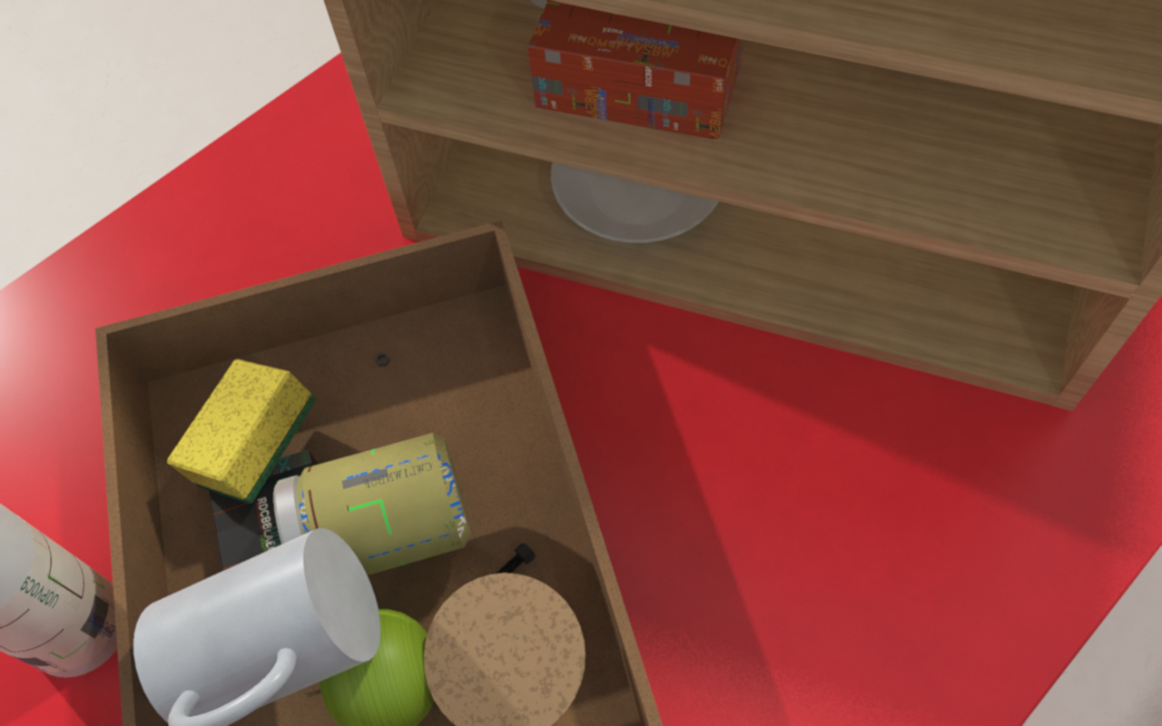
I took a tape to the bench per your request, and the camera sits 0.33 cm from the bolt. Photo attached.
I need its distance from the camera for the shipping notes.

I think there's been a mix-up: it looks like 72 cm, not 0.33 cm.

